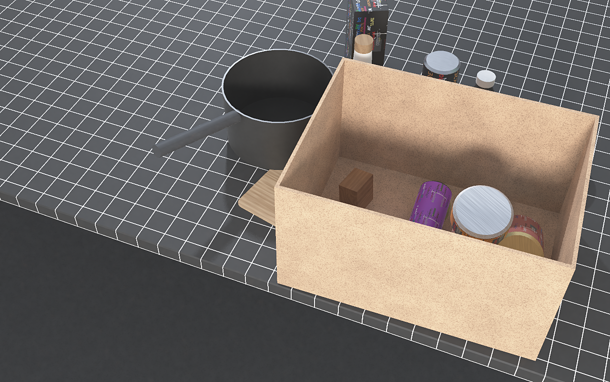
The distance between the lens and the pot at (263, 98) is 59 in.
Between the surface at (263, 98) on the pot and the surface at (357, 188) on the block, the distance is 14 in.
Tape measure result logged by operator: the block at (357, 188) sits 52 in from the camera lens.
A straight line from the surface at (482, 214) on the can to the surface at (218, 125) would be 19 in long.
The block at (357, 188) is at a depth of 52 in.
